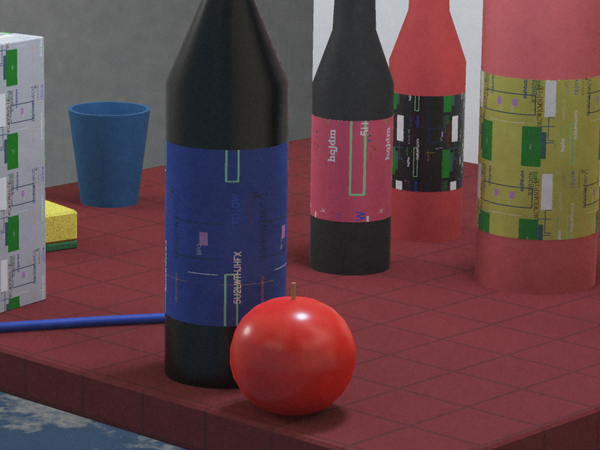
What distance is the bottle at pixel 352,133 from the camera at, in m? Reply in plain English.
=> Maybe 1.79 metres.
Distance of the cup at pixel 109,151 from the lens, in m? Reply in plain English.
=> Its depth is about 2.01 metres.
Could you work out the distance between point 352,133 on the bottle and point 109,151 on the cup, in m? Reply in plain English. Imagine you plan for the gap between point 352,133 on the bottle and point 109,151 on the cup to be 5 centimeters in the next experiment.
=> That's roughly 0.29 metres.
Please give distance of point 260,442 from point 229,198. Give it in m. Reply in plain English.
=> Around 0.15 metres.
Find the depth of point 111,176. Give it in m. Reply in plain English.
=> About 2.02 metres.
